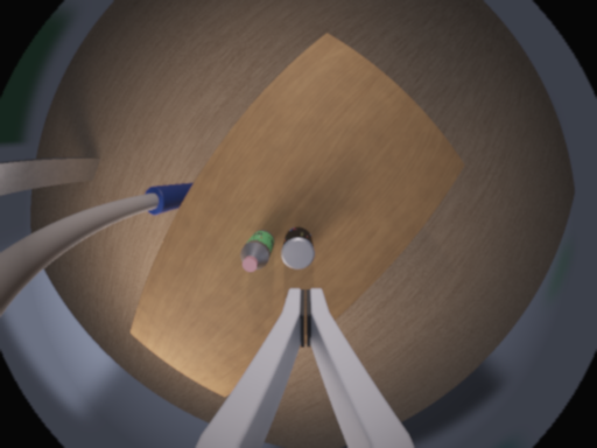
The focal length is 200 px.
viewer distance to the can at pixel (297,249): 0.433 m
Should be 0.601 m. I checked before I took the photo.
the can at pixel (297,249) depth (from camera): 0.601 m
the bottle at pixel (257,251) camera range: 0.577 m
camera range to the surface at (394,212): 0.728 m
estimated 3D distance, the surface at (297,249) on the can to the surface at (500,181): 3.214 m
